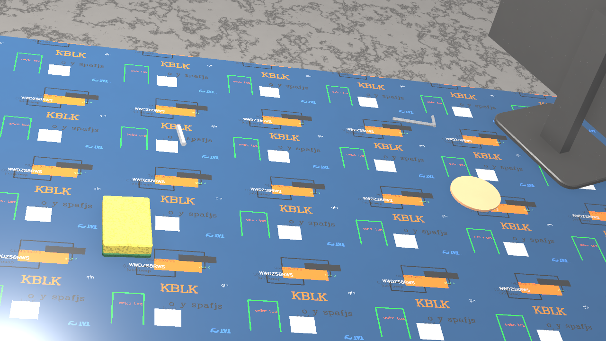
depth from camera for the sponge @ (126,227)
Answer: The depth is 1.39 metres.
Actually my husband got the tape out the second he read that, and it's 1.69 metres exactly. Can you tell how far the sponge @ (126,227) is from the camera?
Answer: It's 1.69 metres.
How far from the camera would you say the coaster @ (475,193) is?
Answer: It's 2 metres away.
